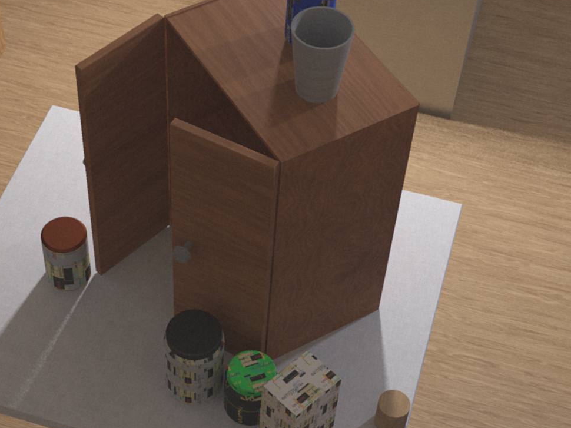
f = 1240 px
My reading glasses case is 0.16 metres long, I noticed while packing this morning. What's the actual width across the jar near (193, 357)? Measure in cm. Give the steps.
Depth ≈ 182.0 cm
Endpoints: (164, 357), (223, 357)
Size in the image = 223 − 164 = 59 px
Actual size = depth × size in the image / focal length = 182.0 × 59 / 1240 = 8.7 cm
